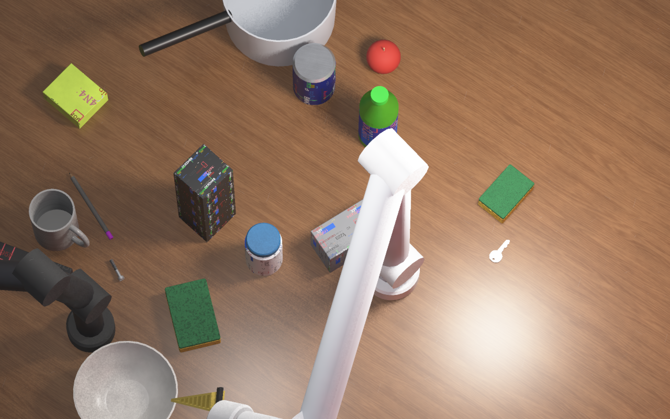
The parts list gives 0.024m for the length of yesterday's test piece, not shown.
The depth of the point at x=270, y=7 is 5.23m.
